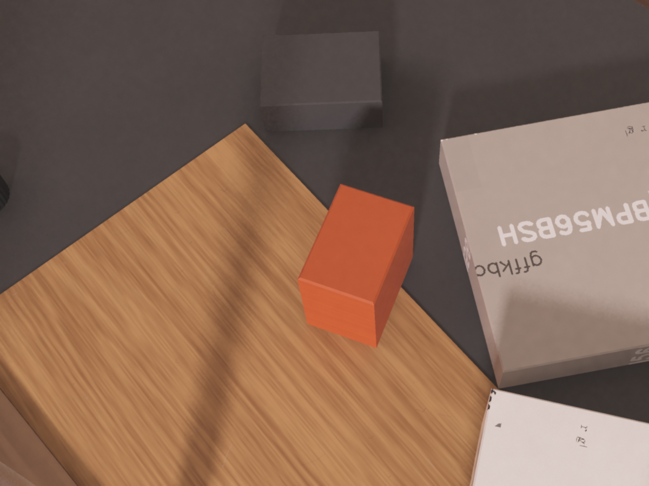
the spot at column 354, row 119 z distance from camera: 569 mm
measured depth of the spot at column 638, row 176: 521 mm
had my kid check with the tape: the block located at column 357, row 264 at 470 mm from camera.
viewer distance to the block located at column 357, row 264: 470 mm
